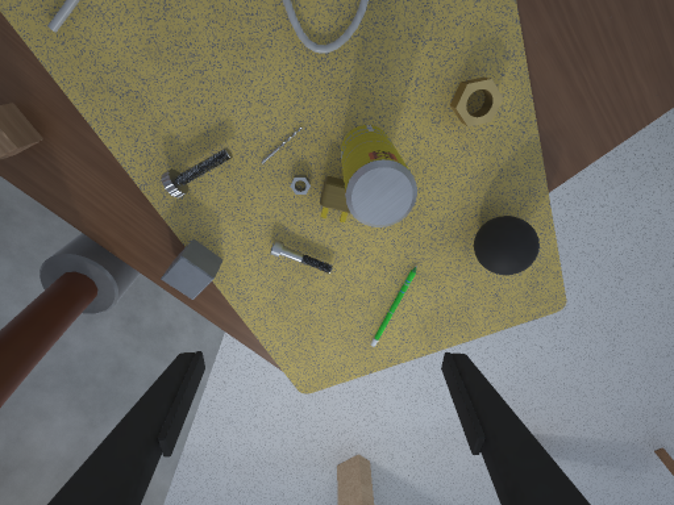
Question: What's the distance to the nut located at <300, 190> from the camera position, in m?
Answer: 0.393 metres.

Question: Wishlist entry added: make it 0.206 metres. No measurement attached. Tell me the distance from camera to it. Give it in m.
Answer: 0.393 metres.

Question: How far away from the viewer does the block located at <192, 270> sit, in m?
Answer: 0.398 metres.

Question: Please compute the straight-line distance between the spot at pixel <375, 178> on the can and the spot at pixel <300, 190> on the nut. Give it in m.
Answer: 0.155 metres.

